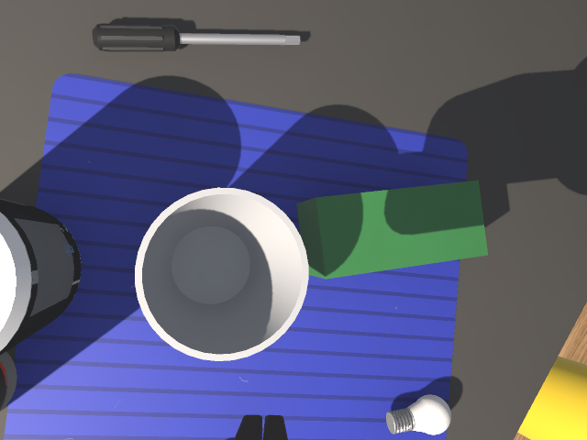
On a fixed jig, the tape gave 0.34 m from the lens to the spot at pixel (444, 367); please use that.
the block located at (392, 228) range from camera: 0.287 m
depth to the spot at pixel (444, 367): 0.34 m
